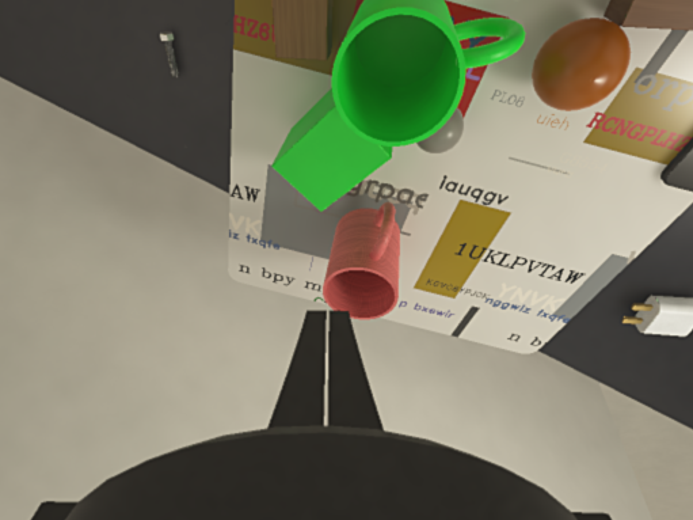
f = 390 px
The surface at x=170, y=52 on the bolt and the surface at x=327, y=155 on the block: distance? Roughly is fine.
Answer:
Roughly 0.16 meters.
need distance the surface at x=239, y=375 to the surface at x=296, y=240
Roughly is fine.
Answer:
Roughly 0.28 meters.
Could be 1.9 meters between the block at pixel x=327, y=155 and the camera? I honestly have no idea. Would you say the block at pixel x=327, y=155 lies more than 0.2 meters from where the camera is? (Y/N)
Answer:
Y.
